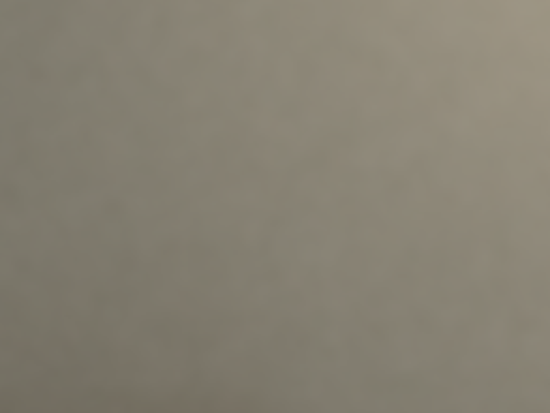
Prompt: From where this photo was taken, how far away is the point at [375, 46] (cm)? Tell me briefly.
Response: The z-distance from the camera to the point at [375, 46] is 13.8 centimeters.

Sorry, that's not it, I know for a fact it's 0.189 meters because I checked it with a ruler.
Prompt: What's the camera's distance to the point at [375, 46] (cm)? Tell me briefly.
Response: Measured from the camera, the point at [375, 46] is 18.9 centimeters away.

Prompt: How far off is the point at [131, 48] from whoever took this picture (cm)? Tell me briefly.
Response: The camera is separated from the point at [131, 48] by 18.9 centimeters.

